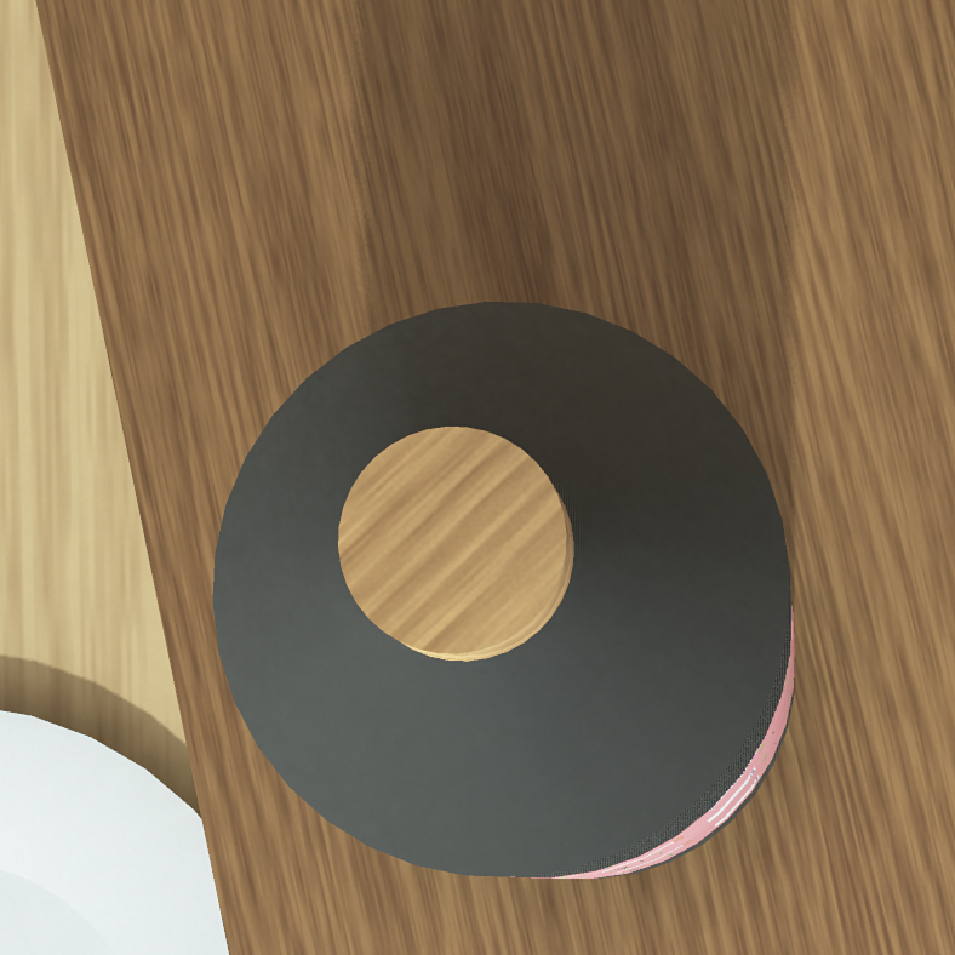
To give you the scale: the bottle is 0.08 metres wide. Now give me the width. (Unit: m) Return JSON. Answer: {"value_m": 0.08}
